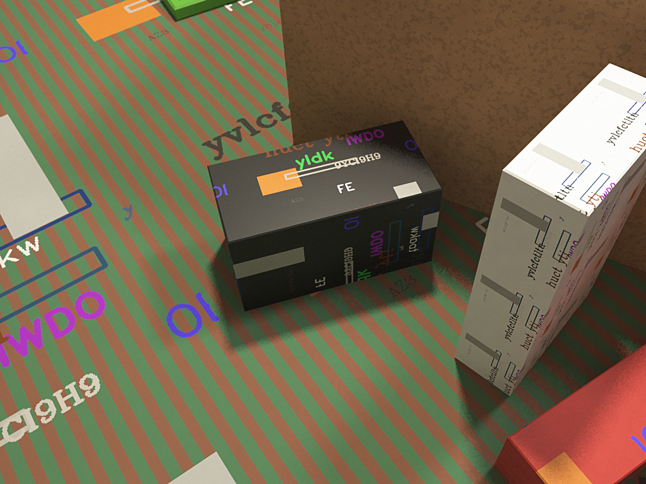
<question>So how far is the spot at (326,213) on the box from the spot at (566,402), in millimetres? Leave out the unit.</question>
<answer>159</answer>
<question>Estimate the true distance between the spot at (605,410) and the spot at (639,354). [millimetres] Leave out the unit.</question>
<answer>40</answer>
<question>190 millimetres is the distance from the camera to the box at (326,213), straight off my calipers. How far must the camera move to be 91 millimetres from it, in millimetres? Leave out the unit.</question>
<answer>99</answer>
